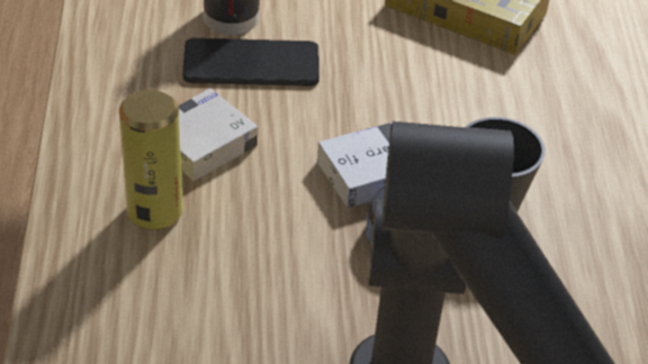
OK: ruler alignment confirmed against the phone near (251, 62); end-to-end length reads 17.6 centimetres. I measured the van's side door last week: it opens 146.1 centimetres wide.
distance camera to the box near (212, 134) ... 159.3 centimetres.
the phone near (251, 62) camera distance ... 172.2 centimetres.
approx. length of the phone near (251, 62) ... 17.6 centimetres.
